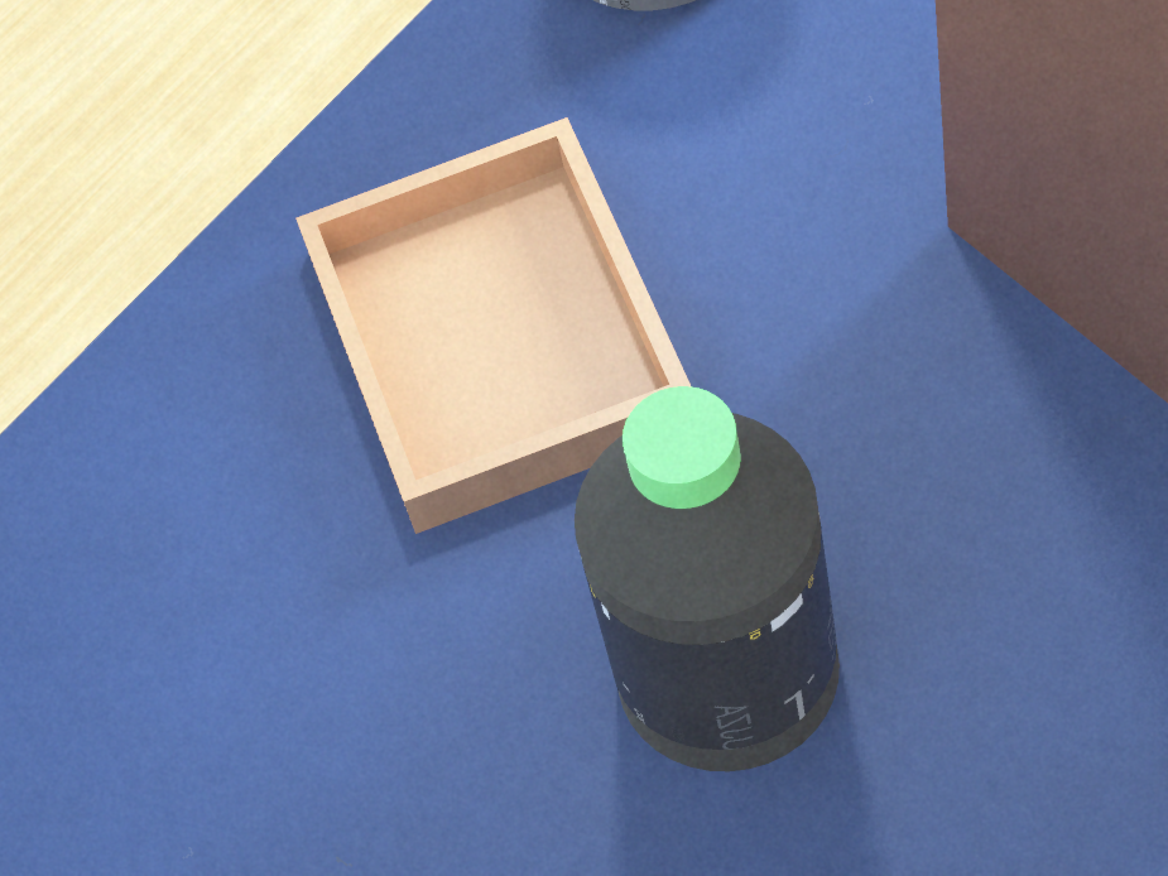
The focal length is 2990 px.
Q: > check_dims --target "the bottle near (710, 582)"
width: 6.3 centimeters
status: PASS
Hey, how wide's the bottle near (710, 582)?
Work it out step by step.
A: Actual span ≈ 6.3 cm, as given
So the width is 6.3 cm.
